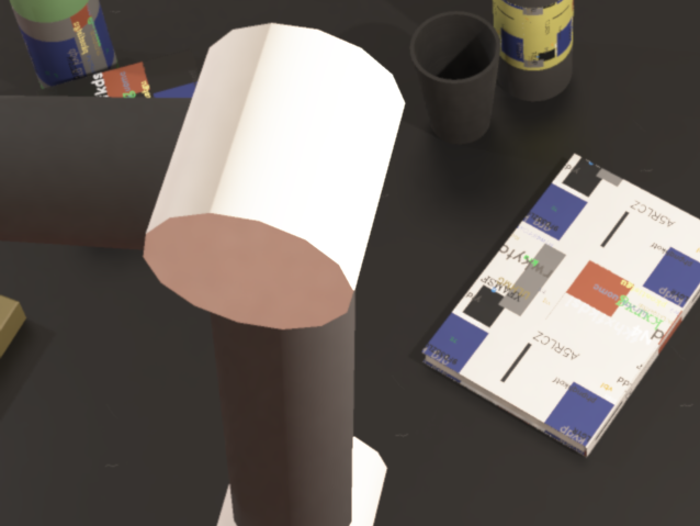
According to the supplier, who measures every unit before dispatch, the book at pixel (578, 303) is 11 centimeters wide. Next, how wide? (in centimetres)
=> 11 centimeters
